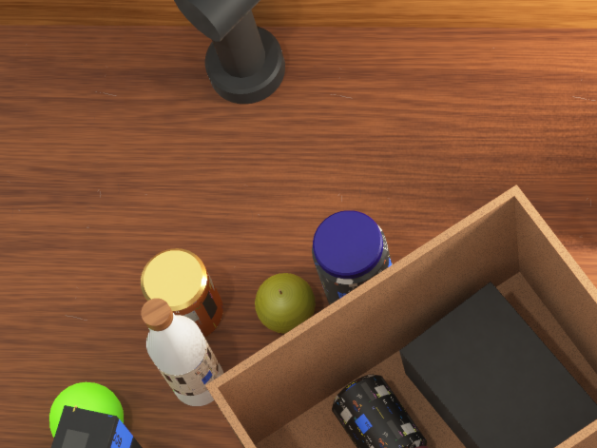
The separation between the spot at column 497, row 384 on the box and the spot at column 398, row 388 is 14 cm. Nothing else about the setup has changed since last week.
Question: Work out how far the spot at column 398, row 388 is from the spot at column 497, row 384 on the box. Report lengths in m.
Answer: 0.14 meters

